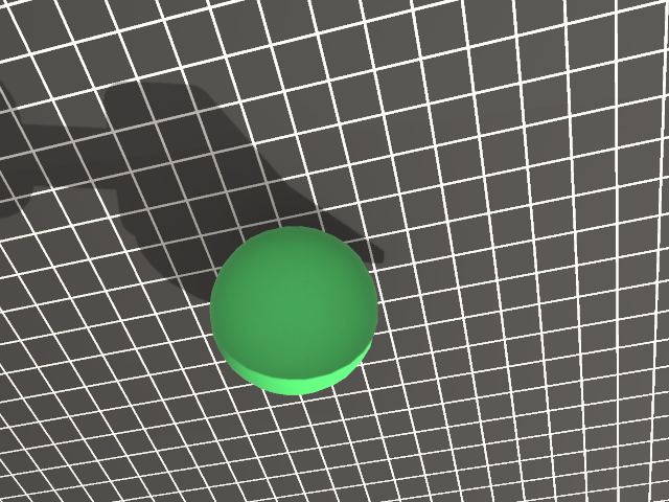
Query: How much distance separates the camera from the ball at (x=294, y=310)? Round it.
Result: 14 centimeters, roughly.
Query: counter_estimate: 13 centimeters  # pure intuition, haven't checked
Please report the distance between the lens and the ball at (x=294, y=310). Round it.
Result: It's 14 centimeters away.
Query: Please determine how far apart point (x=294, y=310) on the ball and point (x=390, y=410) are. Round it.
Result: Approximately 9 centimeters.
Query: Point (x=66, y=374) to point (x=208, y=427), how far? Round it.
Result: Looks like 5 centimeters.
